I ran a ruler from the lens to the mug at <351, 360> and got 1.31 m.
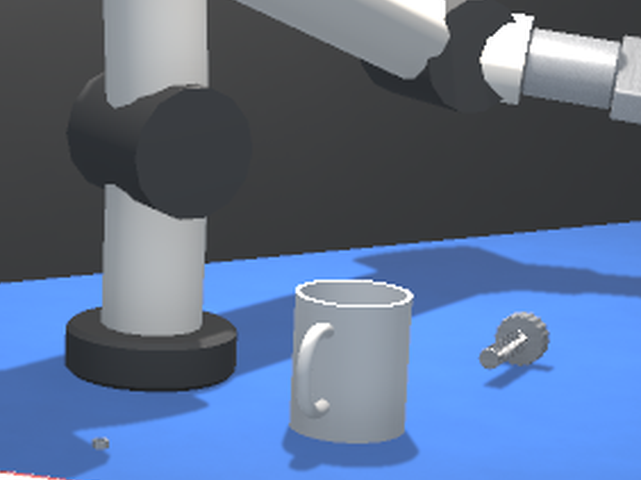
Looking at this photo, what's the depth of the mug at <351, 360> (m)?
1.31 m
